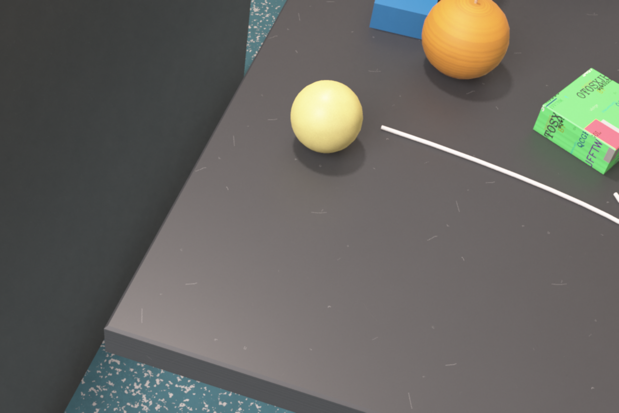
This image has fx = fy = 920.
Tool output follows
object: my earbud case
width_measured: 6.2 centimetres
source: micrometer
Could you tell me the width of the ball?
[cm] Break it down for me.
Depth ≈ 71.2 cm
Edges: (301, 91), (352, 141)
Size in pixels = sqrt((352 - 301)^2 + (141 - 91)^2) = 71 px
Actual size = depth * size in pixels / focal length = 71.2 * 71 / 920 = 5.5 cm
